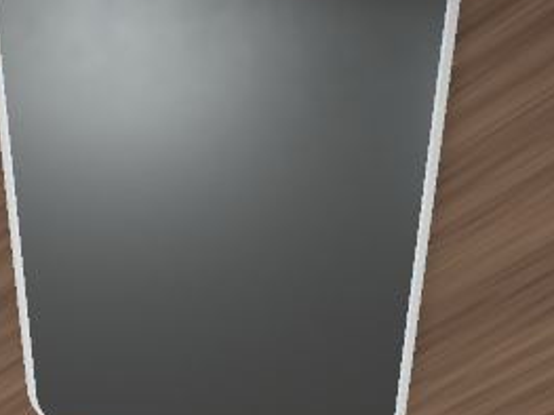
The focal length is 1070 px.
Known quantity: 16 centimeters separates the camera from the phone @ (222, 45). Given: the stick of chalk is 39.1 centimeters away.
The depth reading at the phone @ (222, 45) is 16 centimeters.
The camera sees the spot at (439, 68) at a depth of 16 centimeters.
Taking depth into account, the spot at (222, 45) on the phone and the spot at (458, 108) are 4 centimeters apart.
